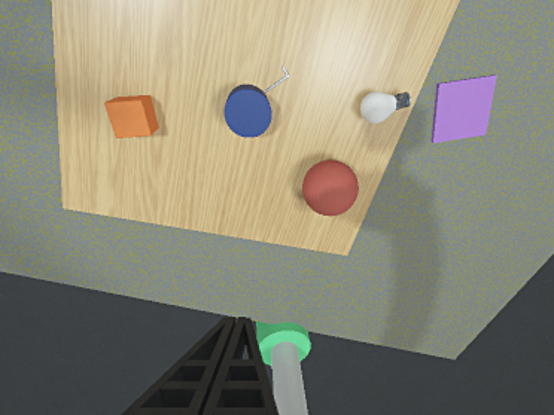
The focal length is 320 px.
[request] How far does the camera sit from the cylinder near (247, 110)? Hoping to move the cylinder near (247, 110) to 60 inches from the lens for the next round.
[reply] 12.7 inches
